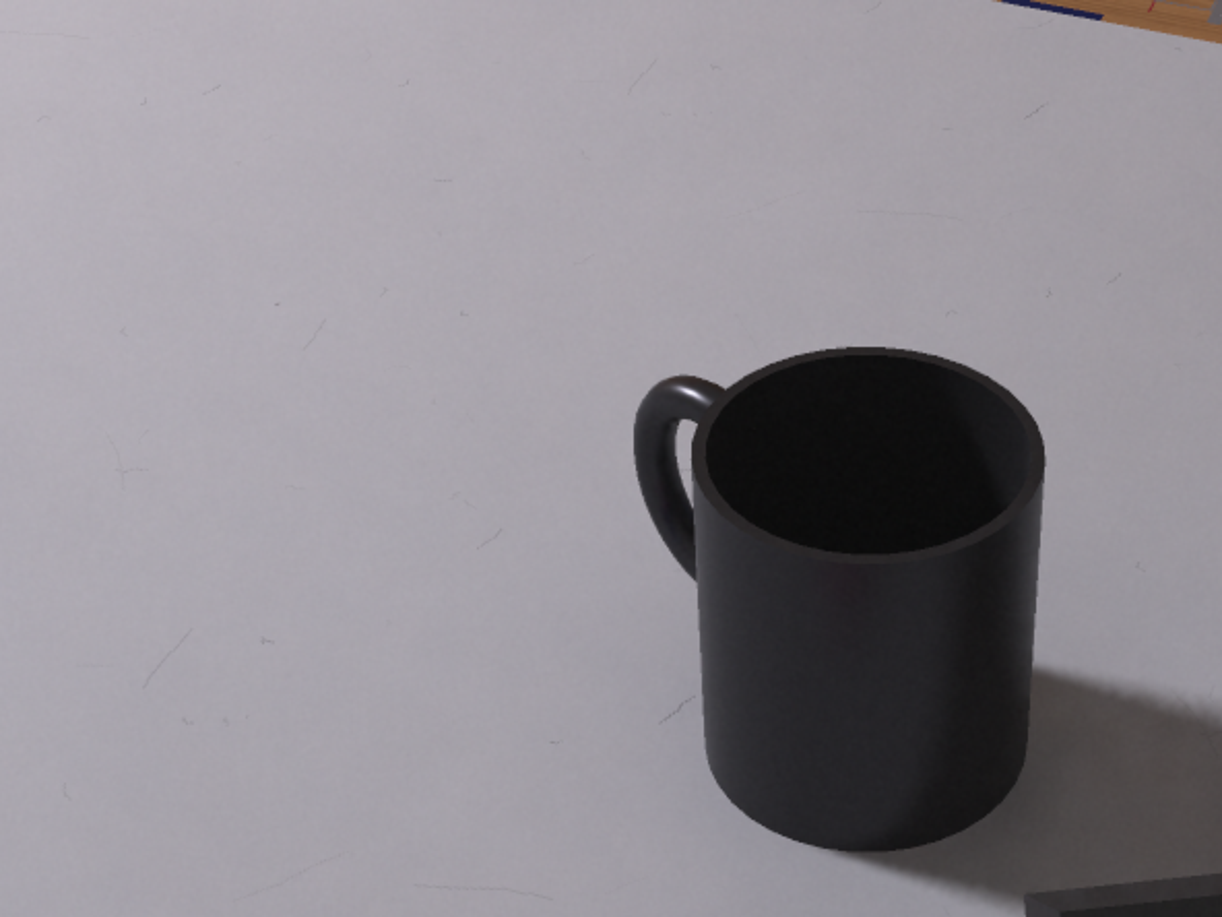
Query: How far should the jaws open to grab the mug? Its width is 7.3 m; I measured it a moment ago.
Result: 7.3 m can't be right. It looks like about 7.3 centimeters.
